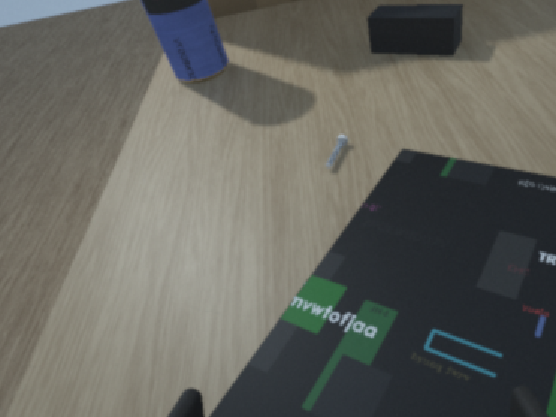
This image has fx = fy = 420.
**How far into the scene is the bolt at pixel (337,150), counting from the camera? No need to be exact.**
Looks like 11 inches.

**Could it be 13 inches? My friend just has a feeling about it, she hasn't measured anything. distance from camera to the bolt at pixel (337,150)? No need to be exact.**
Looks like 11 inches.

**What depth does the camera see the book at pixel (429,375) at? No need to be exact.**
The book at pixel (429,375) sits about 5 inches away.

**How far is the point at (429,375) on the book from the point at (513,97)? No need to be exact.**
approx 9 inches

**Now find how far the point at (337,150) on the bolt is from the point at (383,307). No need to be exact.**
The distance is about 6 inches.

